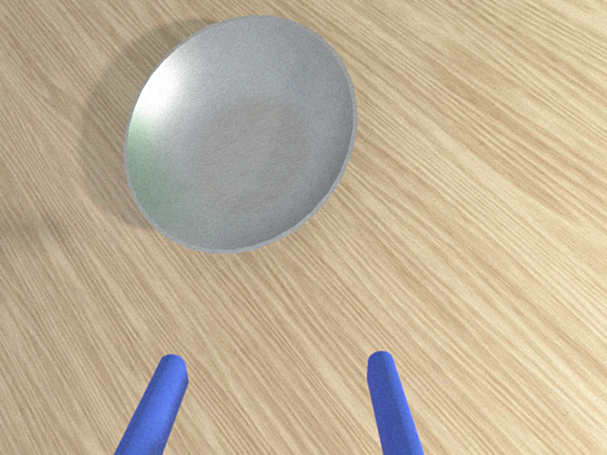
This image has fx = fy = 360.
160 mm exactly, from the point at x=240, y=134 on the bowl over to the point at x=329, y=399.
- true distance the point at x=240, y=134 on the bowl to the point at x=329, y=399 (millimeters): 160
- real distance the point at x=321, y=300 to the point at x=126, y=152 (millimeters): 141
